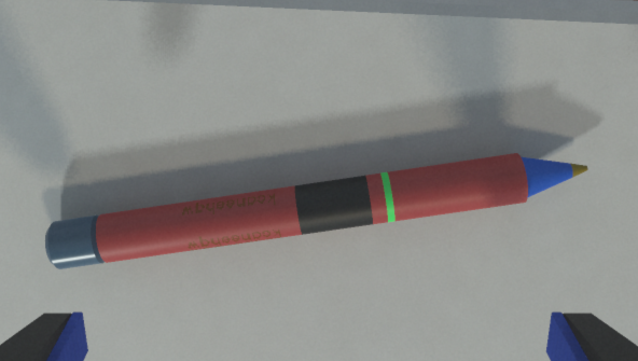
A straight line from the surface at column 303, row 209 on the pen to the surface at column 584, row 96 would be 58 mm long.
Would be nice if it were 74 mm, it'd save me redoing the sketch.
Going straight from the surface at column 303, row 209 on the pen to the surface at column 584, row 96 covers 58 mm.
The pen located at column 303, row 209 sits 135 mm from the camera.
